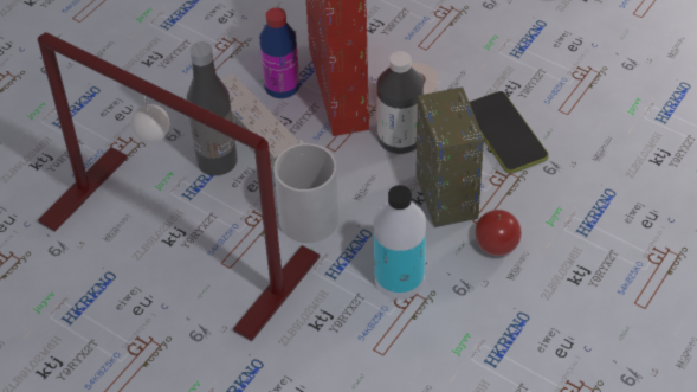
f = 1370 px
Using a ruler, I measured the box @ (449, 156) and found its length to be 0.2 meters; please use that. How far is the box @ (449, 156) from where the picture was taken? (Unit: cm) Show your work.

True size ≈ 20.0 cm (as stated)
Endpoints: (450, 89), (450, 224)
Apparent size = 224 − 89 = 135 px
Distance = focal length × true size ÷ apparent size = 1370 × 20.0 ÷ 135 = 203.0 cm
